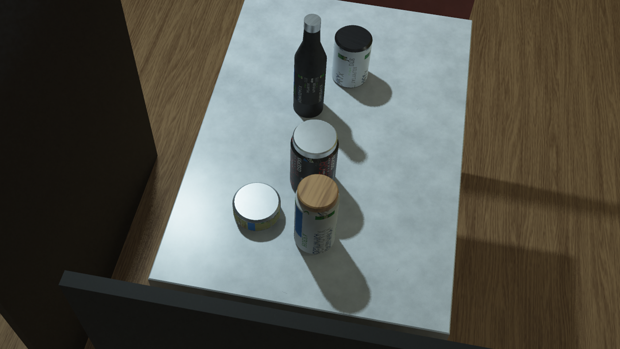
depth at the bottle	50.9 inches
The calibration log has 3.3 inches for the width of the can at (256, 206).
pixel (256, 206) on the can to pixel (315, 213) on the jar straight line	6.2 inches
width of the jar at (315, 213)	2.7 inches
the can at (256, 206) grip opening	3.3 inches
